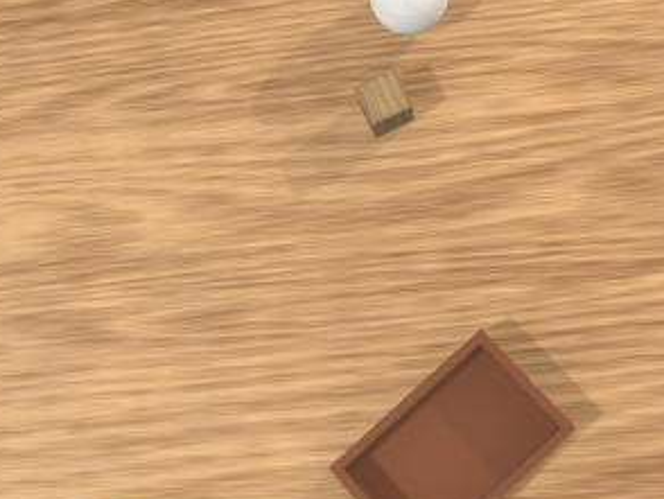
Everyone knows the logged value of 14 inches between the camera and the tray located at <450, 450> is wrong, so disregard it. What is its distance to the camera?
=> 17.6 inches
